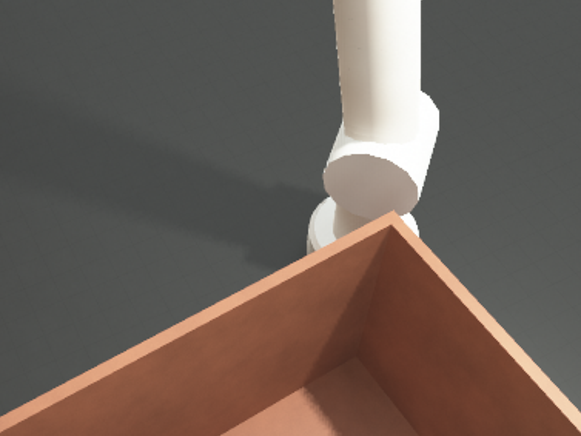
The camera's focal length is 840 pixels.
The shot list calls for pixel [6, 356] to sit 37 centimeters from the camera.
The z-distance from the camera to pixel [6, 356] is 61.7 centimeters.
